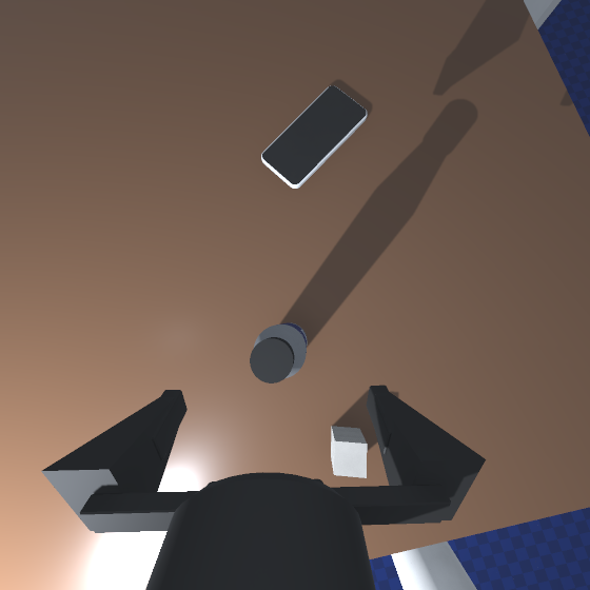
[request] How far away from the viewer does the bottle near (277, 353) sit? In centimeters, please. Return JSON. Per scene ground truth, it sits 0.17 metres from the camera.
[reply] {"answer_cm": 17}
